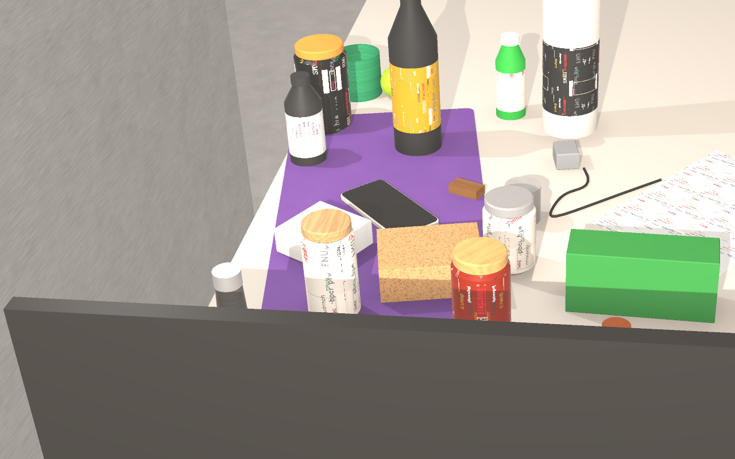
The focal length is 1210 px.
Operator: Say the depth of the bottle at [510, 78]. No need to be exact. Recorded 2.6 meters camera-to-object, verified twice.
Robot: The answer is 2.6 meters.
